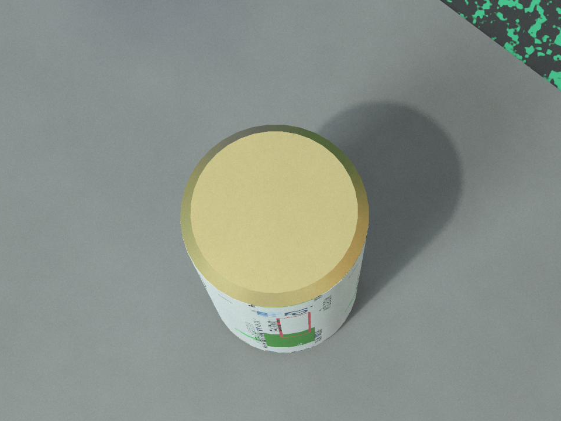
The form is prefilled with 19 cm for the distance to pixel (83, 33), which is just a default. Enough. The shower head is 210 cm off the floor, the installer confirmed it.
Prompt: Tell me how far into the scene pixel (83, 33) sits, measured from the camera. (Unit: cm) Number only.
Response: 52.9

